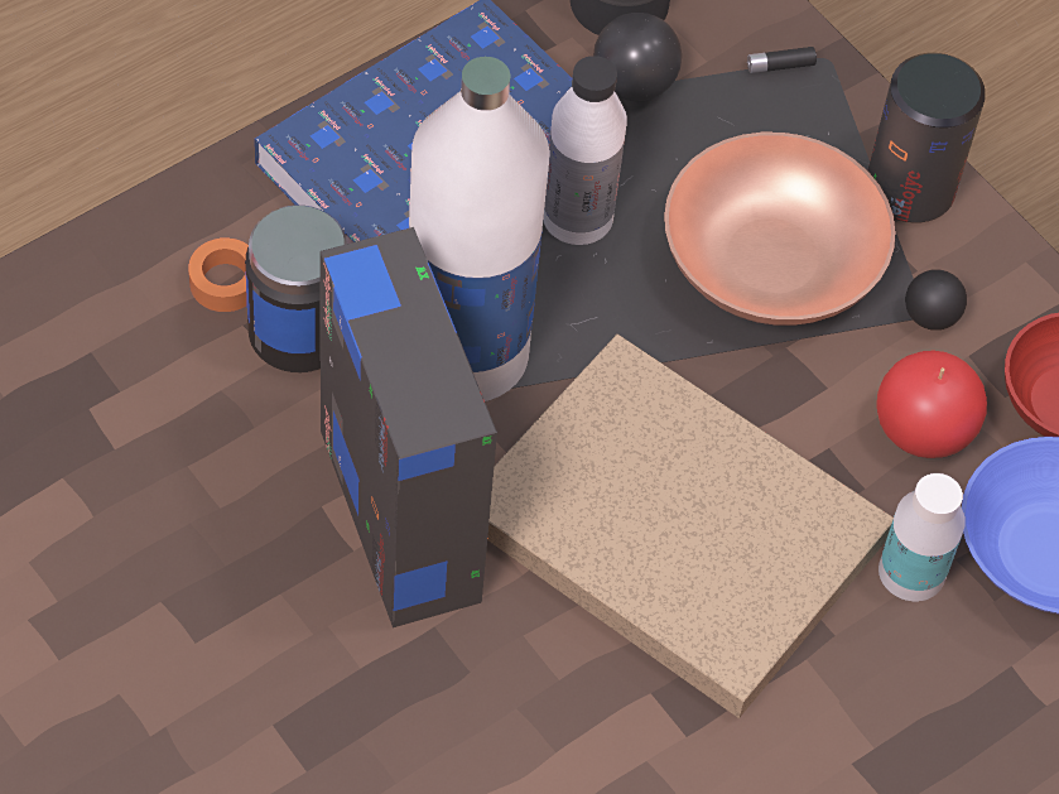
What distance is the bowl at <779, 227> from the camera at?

About 6.9 ft.

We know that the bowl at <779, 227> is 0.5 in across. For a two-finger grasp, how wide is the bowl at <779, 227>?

Roughly 0.5 ft. The 0.5 in figure must have the wrong number or unit.

